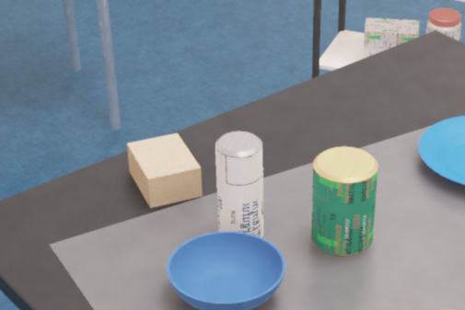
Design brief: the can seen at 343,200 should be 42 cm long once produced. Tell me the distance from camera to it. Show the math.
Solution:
True size ≈ 12.6 cm
Edge pixels: (342, 256), (346, 147)
Size in the image = √((346 − 342)² + (256 − 147)²) = 109 px
Focal length ≈ 1040 px
Depth = focal length × true size ÷ size in the image = 1040 × 12.6 ÷ 109 = 120.2 cm
